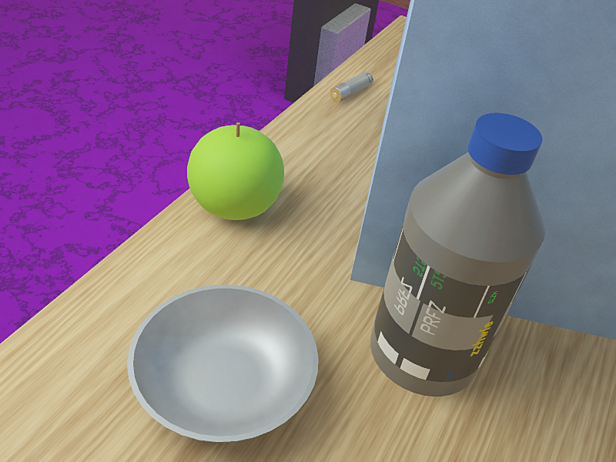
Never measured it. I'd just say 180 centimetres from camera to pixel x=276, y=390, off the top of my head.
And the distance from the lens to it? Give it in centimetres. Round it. about 35 centimetres
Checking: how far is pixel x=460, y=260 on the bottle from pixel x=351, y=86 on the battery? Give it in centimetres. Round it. about 34 centimetres
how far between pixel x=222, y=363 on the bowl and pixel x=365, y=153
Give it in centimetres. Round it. about 25 centimetres
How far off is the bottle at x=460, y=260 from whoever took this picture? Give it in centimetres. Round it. about 30 centimetres
